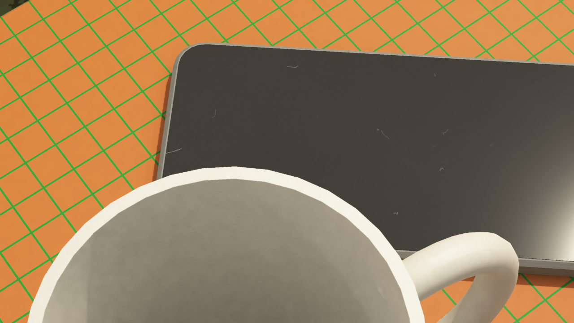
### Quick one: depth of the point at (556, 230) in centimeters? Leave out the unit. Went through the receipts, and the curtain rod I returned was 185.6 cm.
36.6

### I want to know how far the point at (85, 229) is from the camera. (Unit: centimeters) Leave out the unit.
26.3

